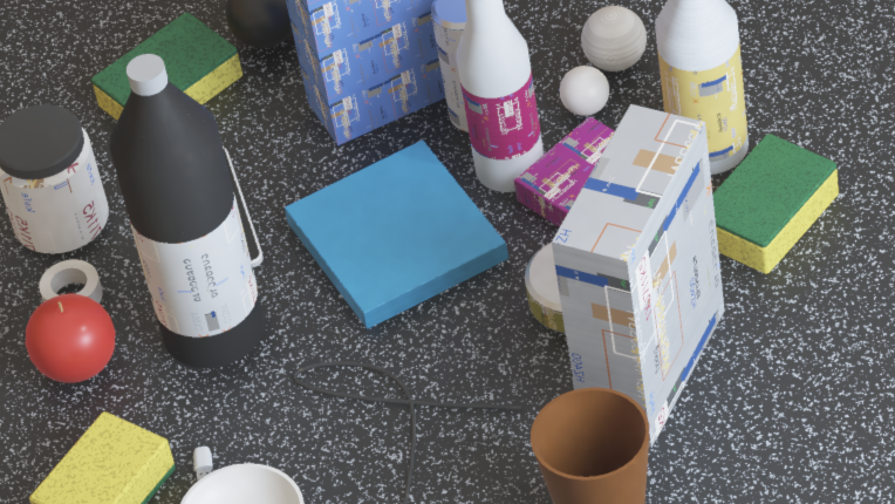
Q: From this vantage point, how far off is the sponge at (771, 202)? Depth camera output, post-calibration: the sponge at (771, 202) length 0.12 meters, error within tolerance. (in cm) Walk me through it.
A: True span ≈ 12.0 cm (as stated)
Edge pixels: (722, 253), (812, 152)
Span in pixels = √((812 - 722)² + (253 - 152)²) = 135 px
Focal length ≈ 3690 px
Distance from the camera = focal length × true span / span in pixels = 3690 × 12.0 / 135 = 328.0 cm
